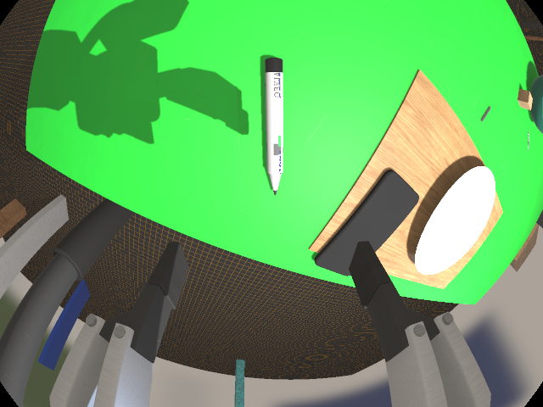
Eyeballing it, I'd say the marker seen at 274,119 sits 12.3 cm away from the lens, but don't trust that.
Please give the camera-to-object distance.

16.6 cm or so.

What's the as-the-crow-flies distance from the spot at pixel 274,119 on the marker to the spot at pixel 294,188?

Approximately 7.9 cm.

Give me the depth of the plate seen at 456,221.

Approximately 25.1 cm.

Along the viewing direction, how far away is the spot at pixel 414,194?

About 21.4 cm.

